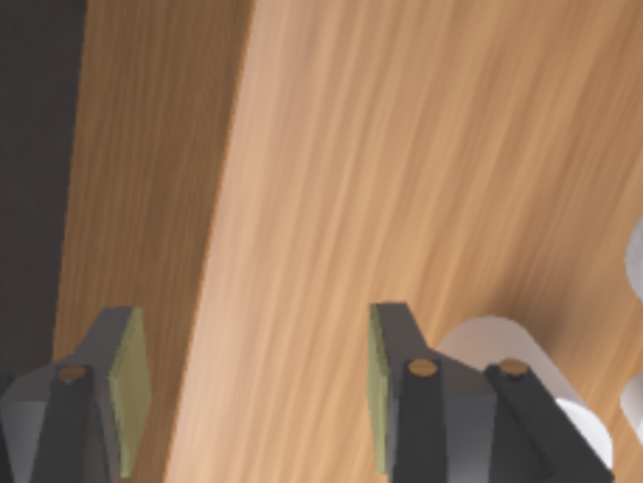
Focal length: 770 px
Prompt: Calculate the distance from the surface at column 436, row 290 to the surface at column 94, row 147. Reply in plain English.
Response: From the surface at column 436, row 290 to the surface at column 94, row 147 it is 102.6 centimetres.

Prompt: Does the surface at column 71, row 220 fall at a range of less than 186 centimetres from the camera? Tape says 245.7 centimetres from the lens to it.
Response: no

